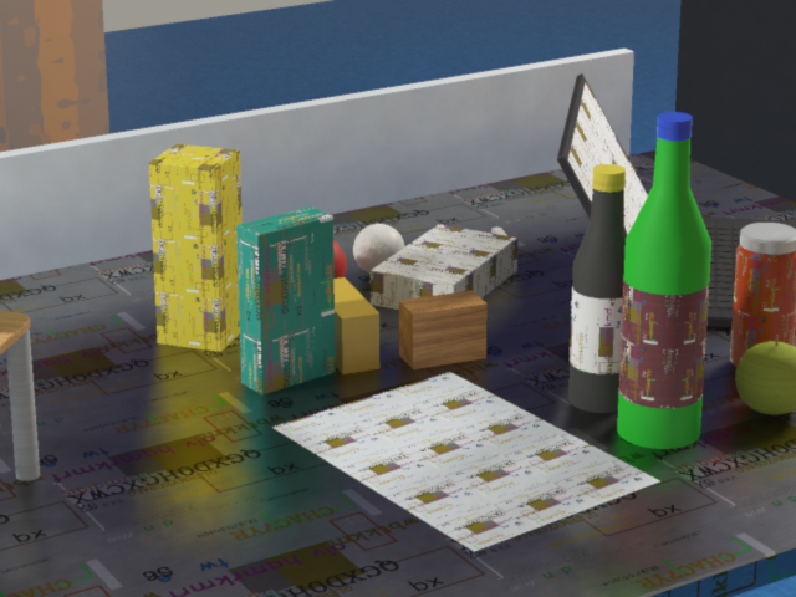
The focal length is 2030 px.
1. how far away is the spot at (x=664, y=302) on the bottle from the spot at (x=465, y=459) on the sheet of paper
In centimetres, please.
about 23 cm
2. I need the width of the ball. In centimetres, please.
about 5 cm
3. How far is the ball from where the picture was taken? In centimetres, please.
about 221 cm
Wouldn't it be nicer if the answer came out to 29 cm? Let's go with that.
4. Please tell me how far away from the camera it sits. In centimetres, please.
about 221 cm
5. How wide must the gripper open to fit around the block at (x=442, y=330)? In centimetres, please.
about 9 cm
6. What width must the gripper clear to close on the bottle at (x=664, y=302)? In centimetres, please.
about 7 cm
